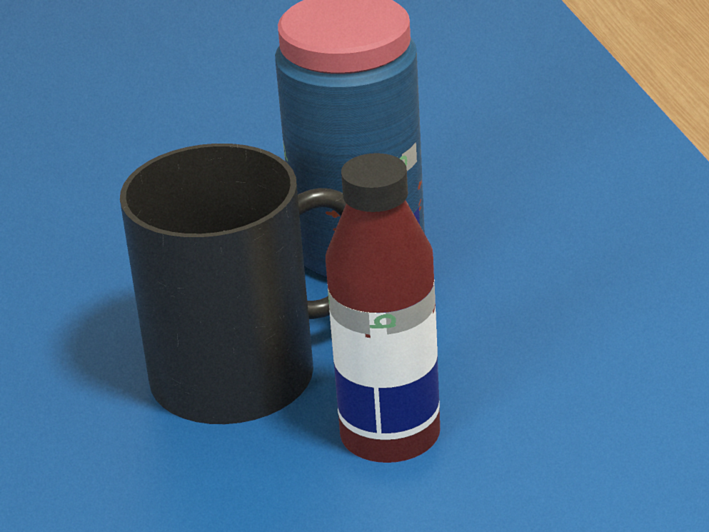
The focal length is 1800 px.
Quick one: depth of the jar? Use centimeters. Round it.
~94 cm
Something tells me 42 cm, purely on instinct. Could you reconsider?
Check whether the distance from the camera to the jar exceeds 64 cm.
yep
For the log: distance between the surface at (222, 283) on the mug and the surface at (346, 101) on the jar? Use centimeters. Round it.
~13 cm
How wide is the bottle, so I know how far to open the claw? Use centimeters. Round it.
~5 cm
